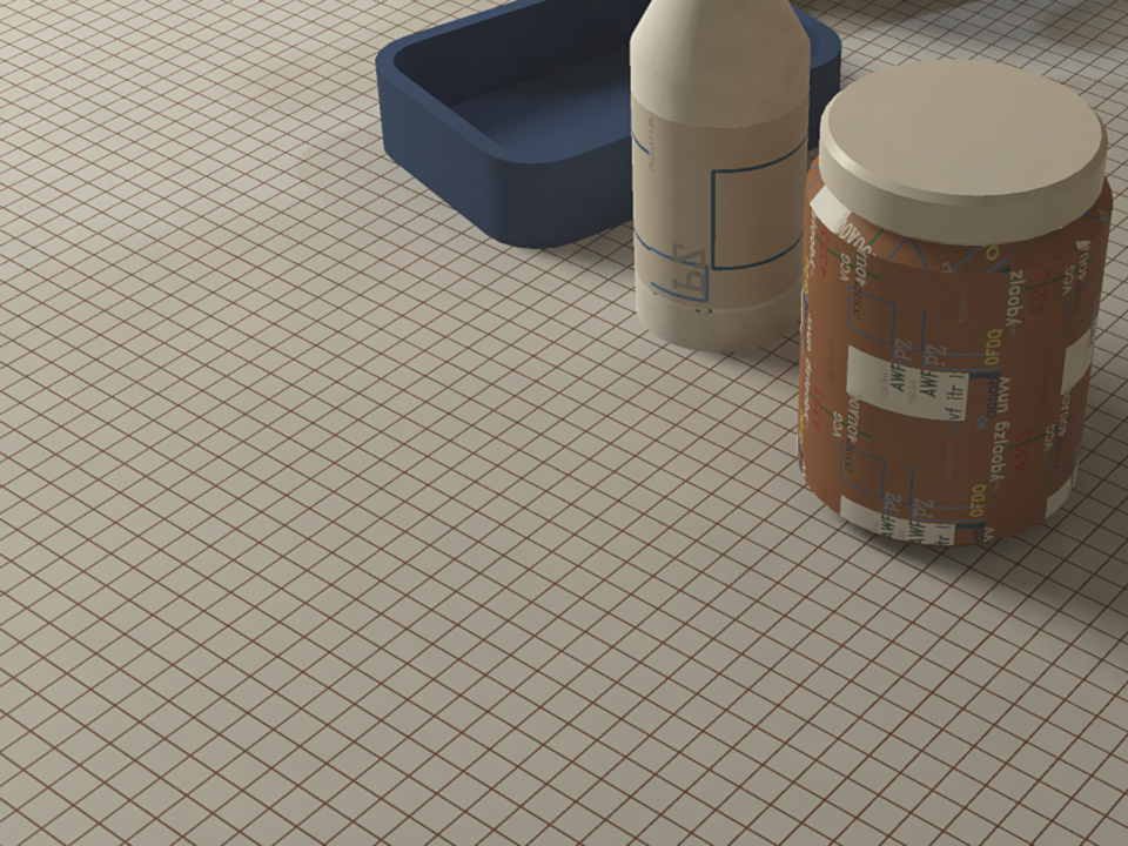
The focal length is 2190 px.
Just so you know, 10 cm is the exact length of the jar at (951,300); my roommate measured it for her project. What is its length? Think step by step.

Real span: about 10.0 cm (your figure)
No estimate is needed, so the answer is 10.0 cm.
